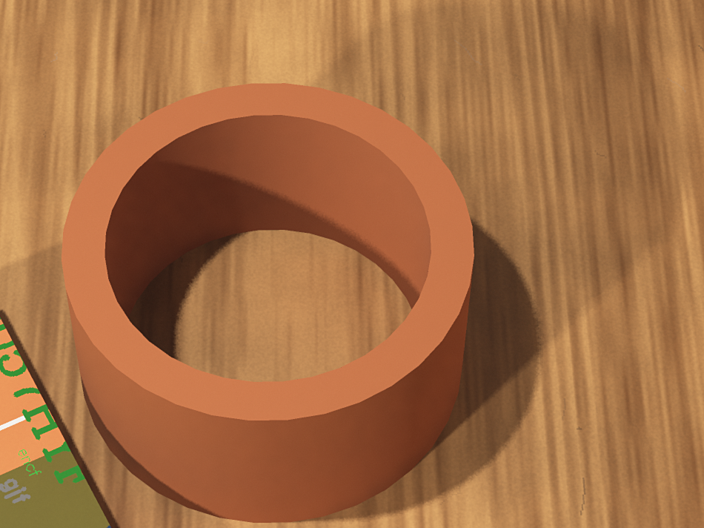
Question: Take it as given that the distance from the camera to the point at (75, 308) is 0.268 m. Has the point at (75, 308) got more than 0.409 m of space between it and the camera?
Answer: no

